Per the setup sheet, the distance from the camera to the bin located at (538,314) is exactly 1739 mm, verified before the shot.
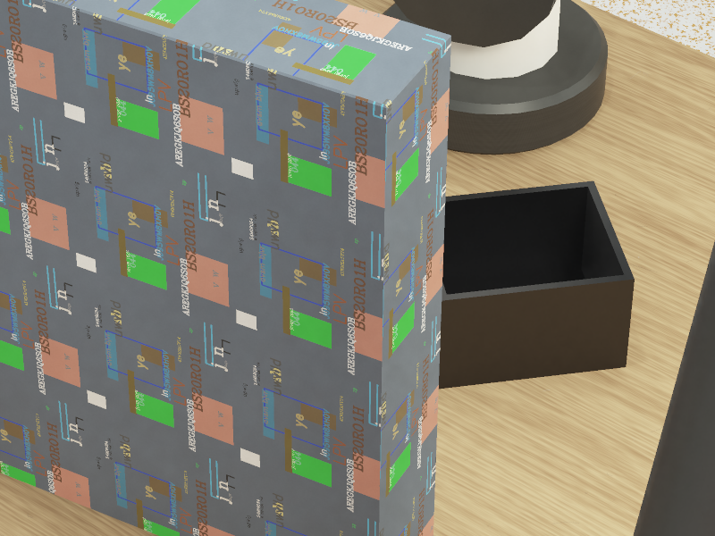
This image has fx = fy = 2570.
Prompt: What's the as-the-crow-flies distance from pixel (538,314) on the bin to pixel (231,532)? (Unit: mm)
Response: 272 mm

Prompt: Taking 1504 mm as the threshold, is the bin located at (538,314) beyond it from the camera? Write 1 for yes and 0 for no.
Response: 1

